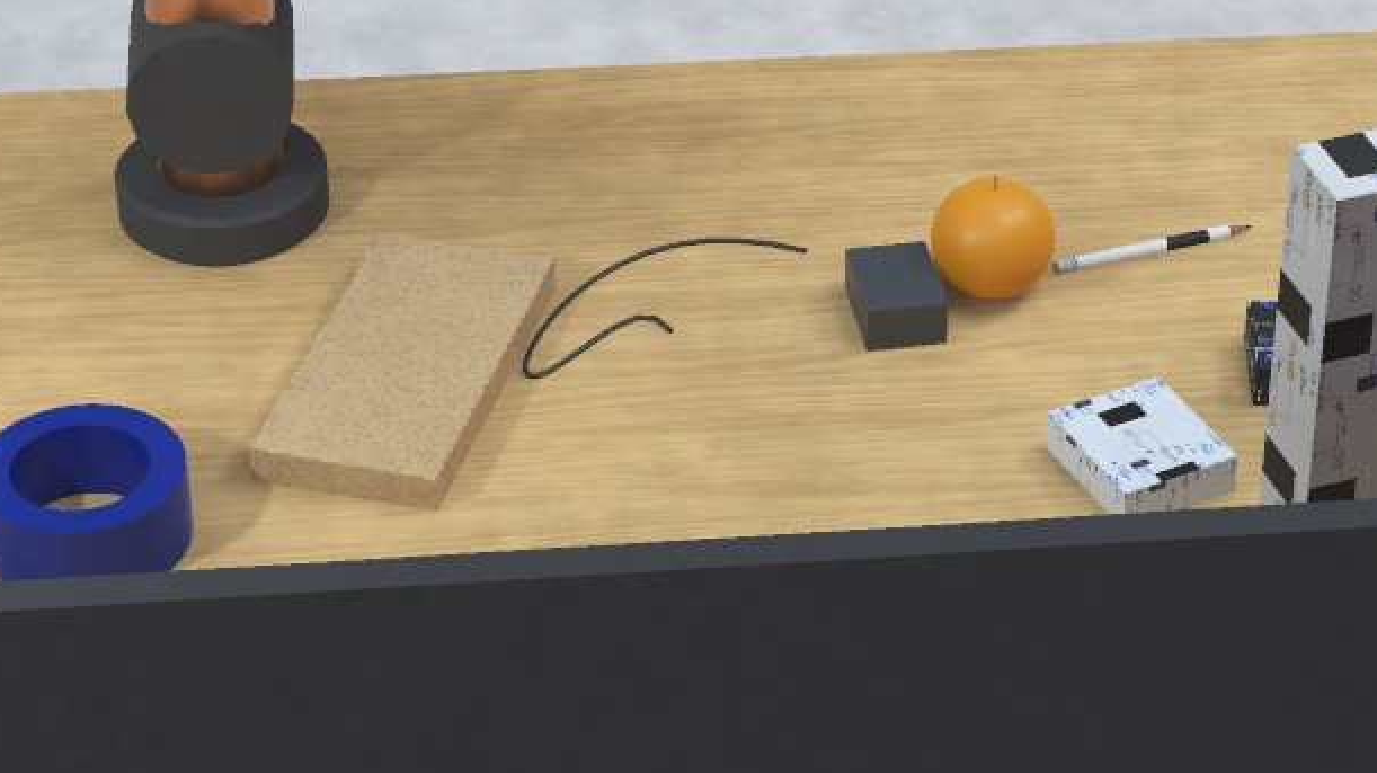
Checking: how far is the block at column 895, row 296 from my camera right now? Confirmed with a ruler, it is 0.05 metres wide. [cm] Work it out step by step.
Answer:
True size = 5.0 cm (your figure)
Opposite edges: (851, 300), (943, 290)
Apparent size = √((943 - 851)² + (300 - 290)²) = 93 px
Focal length ≈ 4120 px
Distance from the camera = focal length · true size / apparent size = 4120 · 5.0 / 93 = 221.5 cm
